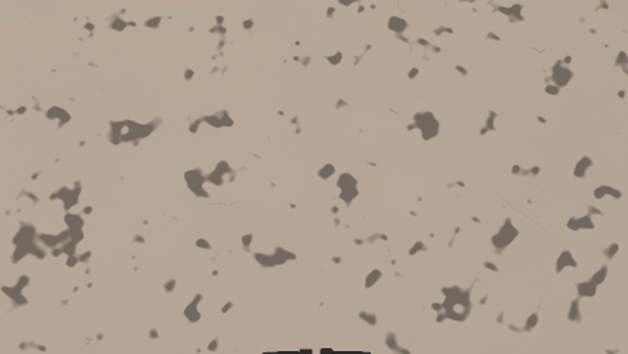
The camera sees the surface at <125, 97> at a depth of 30 centimetres.
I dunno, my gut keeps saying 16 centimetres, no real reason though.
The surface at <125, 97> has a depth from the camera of 30 centimetres.
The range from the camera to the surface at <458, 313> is 27.8 centimetres.
